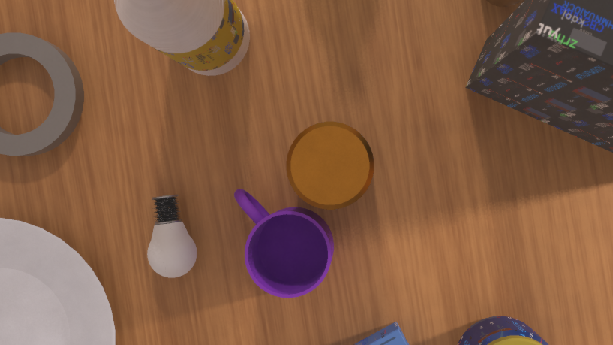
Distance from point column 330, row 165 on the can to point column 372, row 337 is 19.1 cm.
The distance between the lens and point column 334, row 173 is 67.8 cm.
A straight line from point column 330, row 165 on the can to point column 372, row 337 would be 19.1 cm long.
